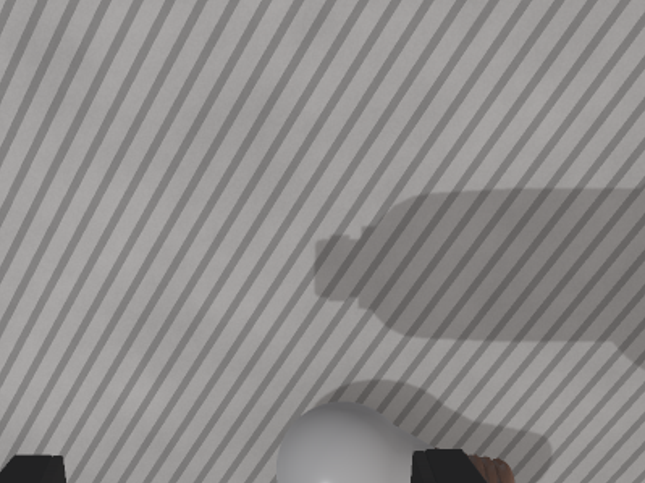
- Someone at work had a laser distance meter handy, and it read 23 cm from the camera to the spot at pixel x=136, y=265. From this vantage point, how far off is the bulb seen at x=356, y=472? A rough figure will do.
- 21 cm.
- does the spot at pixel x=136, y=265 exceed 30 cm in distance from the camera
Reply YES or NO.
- NO.
